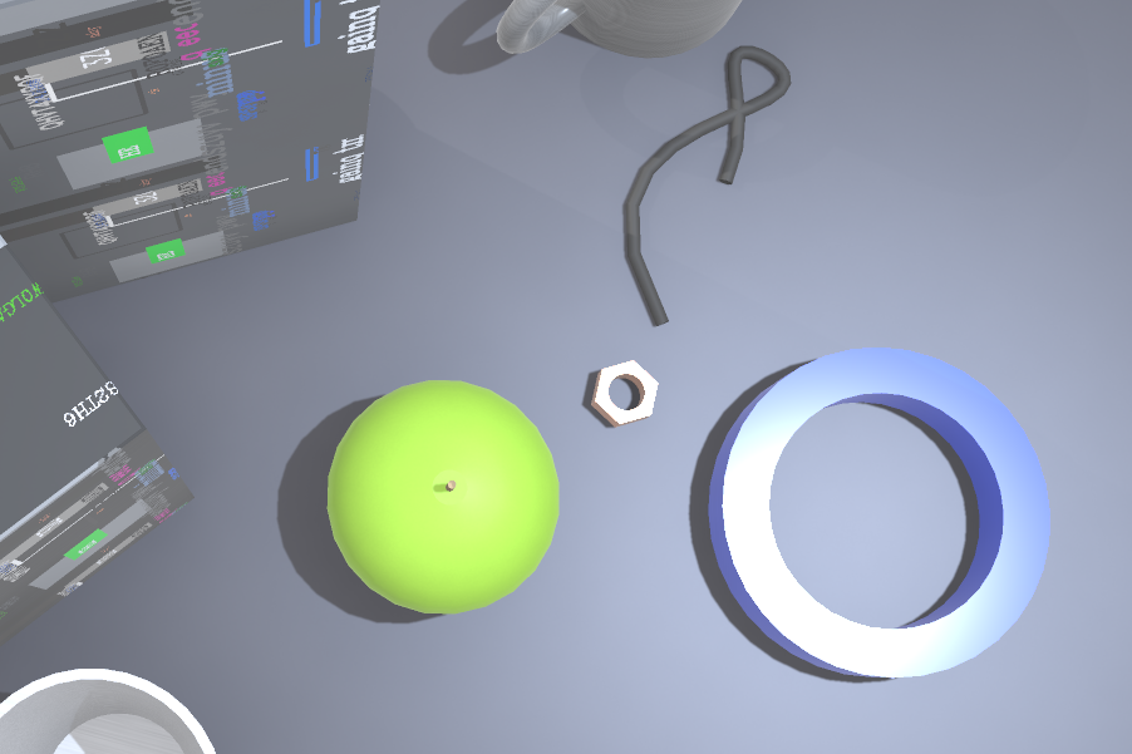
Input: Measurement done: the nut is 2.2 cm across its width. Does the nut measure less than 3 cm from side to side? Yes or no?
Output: yes
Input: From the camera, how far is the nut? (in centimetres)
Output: ~69.4 cm
